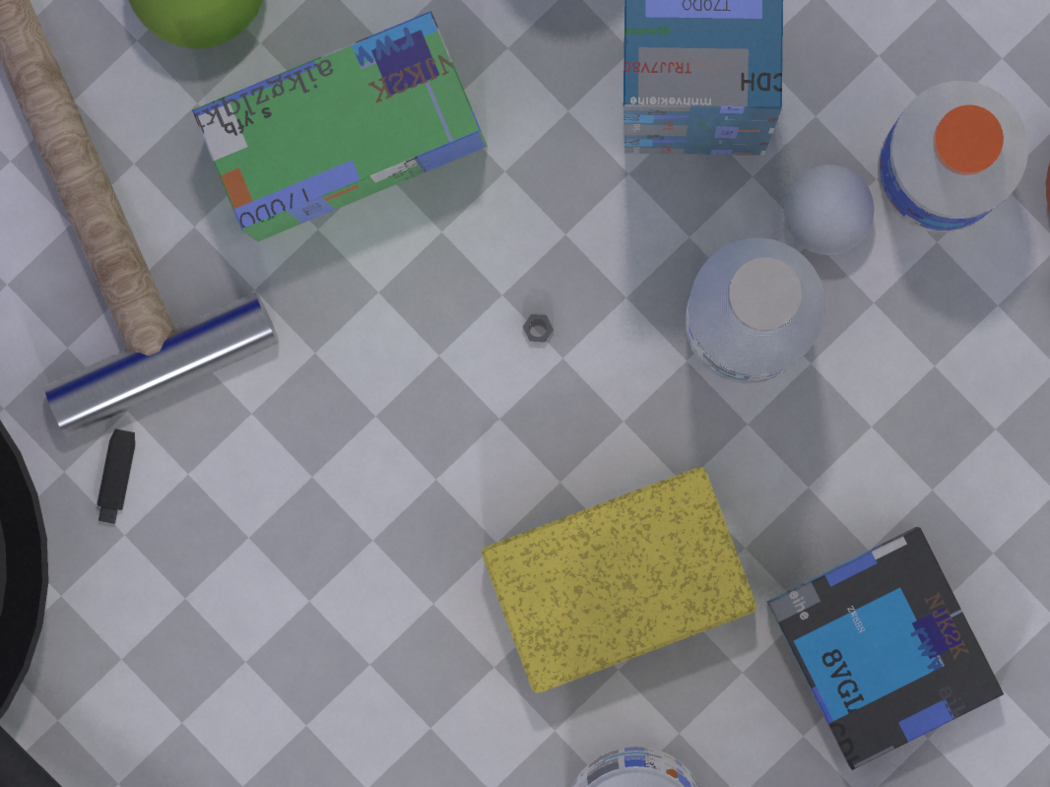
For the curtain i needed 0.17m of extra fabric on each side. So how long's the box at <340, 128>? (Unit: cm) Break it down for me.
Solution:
Depth ≈ 162.4 cm
Edge pixels: (219, 178), (458, 79)
Apparent span = √((458 - 219)² + (178 - 79)²) = 259 px
Focal length ≈ 3520 px
Real span = depth · apparent span / focal length = 162.4 · 259 / 3520 = 11.9 cm
